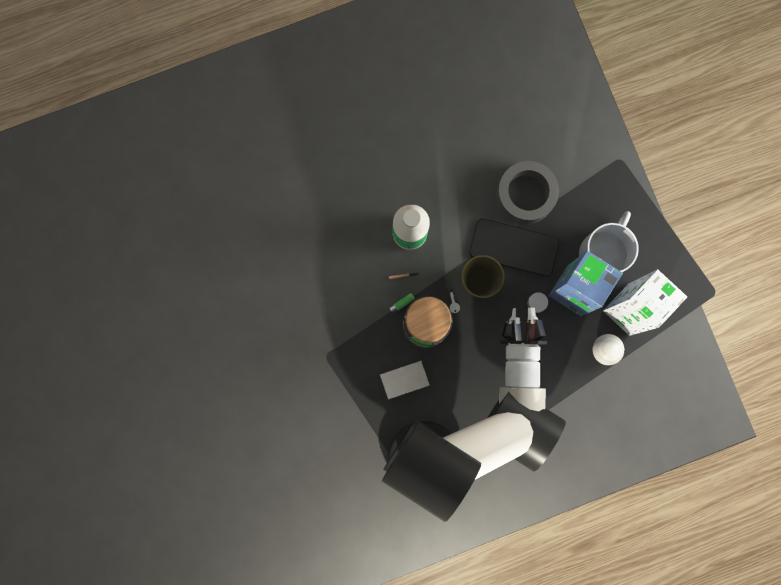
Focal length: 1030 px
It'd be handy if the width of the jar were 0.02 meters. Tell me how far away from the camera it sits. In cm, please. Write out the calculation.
Physical span ~ 8.5 cm
Opposite edges: (403, 321), (452, 321)
Apparent span = 452 - 403 = 49 px
Depth = focal length * physical span / apparent span = 1030 * 8.5 / 49 = 178.7 cm
